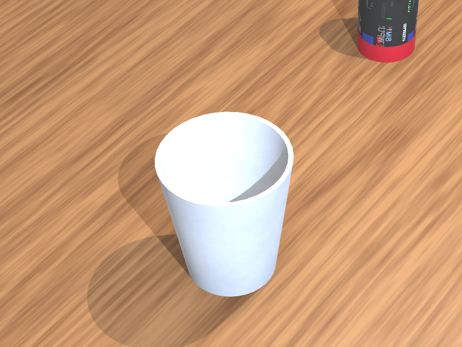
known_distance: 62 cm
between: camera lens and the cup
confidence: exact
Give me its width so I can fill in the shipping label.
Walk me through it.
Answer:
Distance from the camera = 62.0 cm, as given
Opposite edges: (172, 221), (289, 183)
Span in the image = √((289 − 172)² + (221 − 183)²) = 123 px
Focal length ≈ 1070 px
Real span = distance from the camera × span in the image ÷ focal length = 62.0 × 123 ÷ 1070 = 7.1 cm
